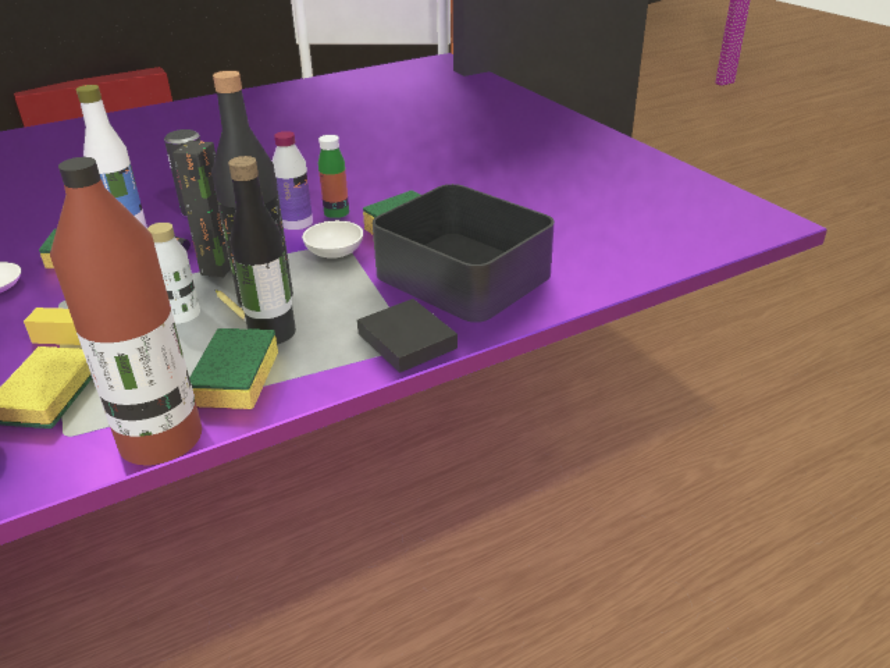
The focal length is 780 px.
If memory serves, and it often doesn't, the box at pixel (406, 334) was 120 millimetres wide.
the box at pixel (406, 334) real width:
89 millimetres
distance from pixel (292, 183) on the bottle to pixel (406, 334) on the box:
383 millimetres
